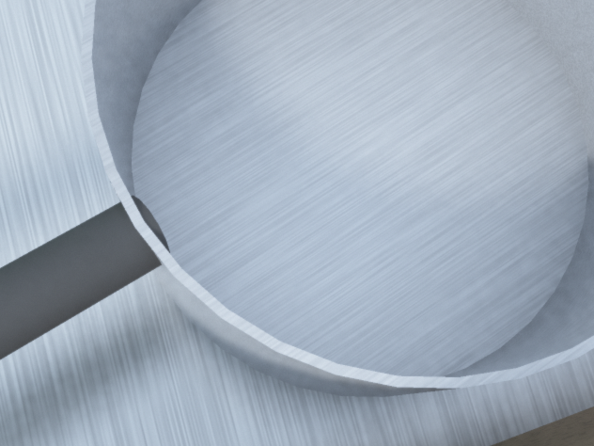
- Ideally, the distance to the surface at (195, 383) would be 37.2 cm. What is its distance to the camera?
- 37.5 cm.
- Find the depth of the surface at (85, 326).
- 37.6 cm.
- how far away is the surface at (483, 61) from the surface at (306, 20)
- 7.6 cm.
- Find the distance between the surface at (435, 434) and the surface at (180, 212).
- 13.2 cm.
